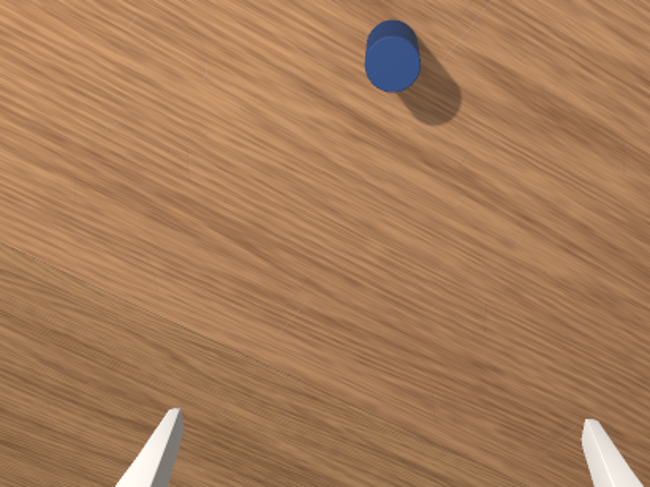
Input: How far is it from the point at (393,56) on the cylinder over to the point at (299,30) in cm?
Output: Roughly 6.5 centimetres
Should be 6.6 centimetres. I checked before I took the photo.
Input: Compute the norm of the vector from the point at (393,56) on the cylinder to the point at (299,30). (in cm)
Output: 6.6 centimetres
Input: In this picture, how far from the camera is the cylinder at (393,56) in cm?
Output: Roughly 44.1 centimetres
